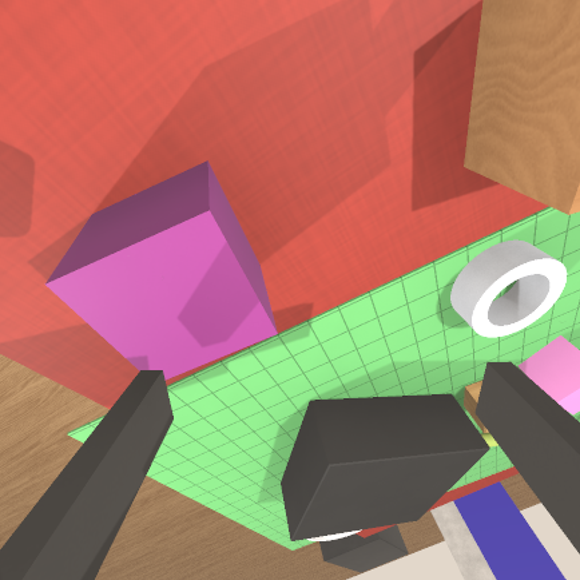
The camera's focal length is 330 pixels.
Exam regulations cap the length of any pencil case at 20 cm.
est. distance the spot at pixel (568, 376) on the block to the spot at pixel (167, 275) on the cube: 25 cm
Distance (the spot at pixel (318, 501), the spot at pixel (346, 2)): 24 cm
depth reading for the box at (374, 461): 18 cm
